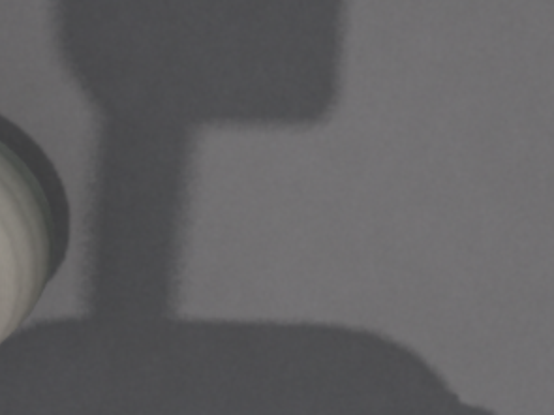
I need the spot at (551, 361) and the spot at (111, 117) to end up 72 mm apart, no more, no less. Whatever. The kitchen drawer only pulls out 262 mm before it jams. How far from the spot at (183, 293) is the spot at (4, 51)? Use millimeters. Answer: 55 mm
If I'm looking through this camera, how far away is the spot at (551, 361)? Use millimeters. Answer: 117 mm
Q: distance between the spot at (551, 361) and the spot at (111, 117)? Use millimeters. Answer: 98 mm
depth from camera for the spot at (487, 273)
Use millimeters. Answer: 113 mm
